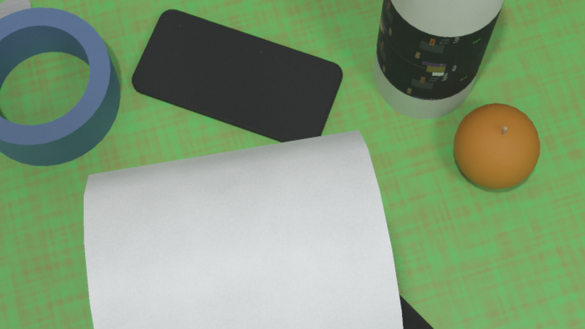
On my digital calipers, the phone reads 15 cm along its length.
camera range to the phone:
85.2 cm
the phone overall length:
15 cm
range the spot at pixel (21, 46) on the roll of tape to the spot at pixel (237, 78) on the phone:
16.4 cm
